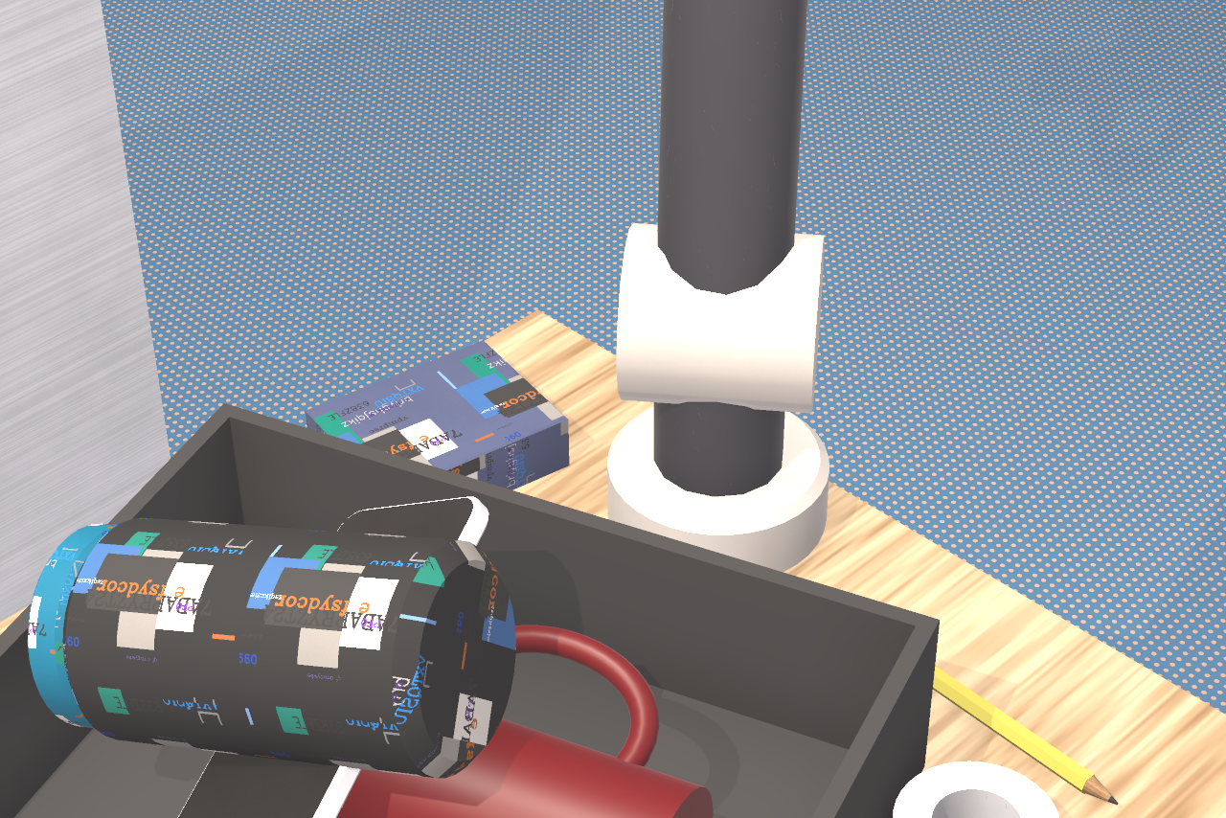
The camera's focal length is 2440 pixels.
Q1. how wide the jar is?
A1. 0.075m wide.

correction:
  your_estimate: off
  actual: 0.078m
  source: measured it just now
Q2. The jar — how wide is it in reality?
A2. 0.078m

